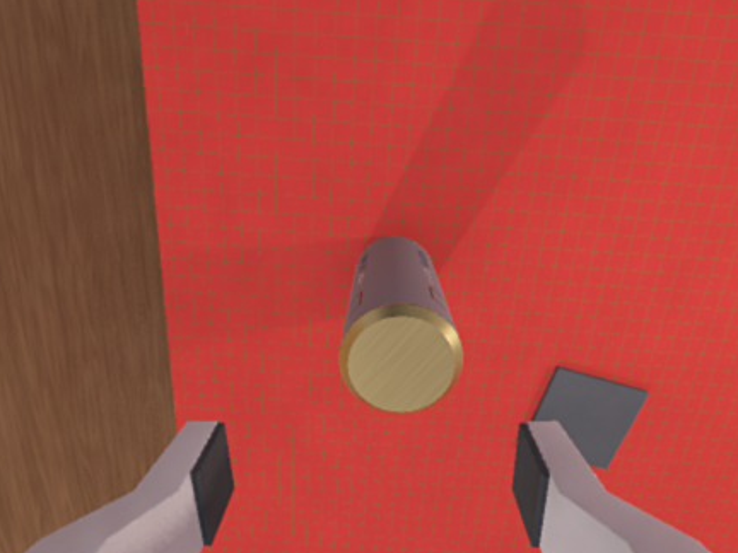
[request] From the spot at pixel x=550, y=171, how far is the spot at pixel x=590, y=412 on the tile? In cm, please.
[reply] 18.3 cm.
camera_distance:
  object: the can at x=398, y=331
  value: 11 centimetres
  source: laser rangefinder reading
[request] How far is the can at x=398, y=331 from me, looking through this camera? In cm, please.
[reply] 11 cm.
